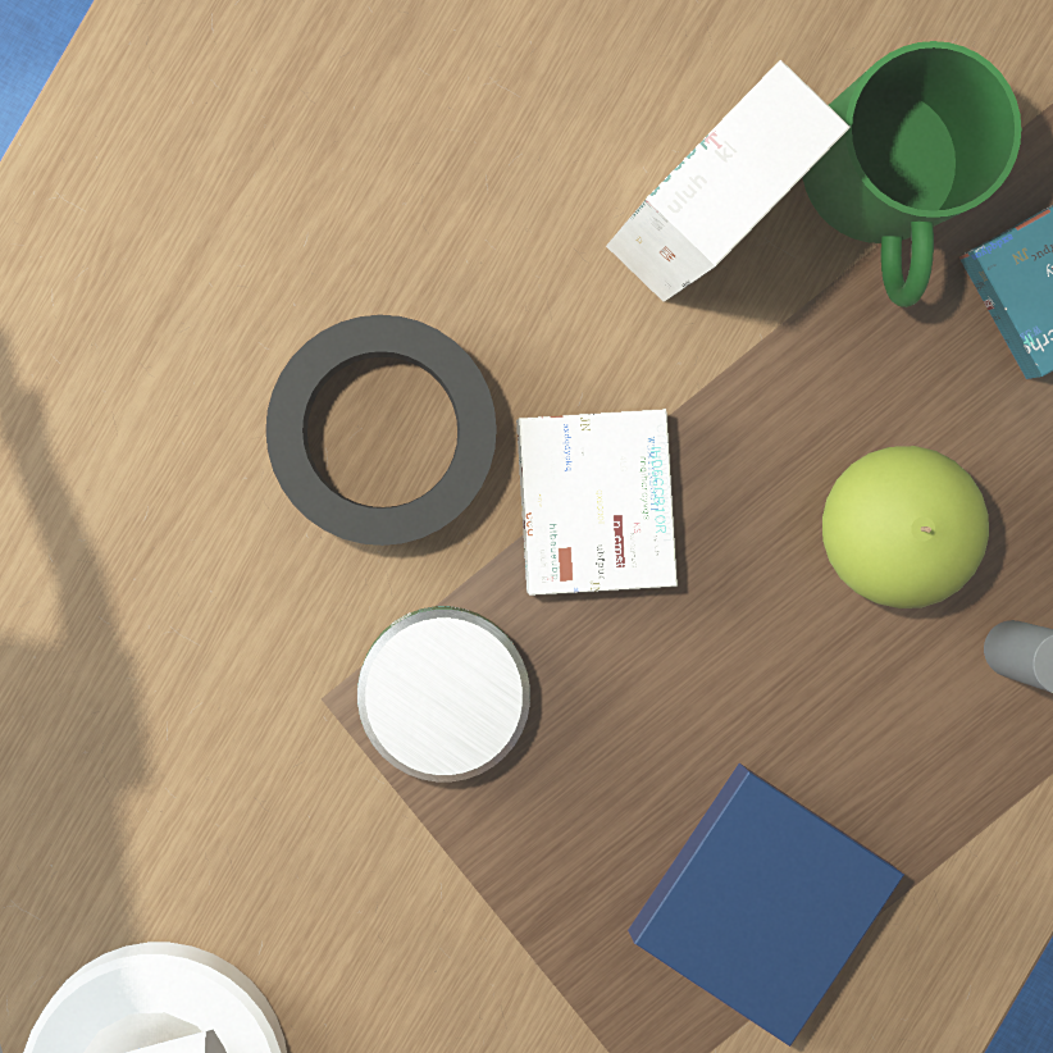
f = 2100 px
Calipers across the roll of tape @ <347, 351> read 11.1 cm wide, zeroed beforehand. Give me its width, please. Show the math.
Physical size = 11.1 cm, as given
No estimate is needed, so the answer is 11.1 cm.
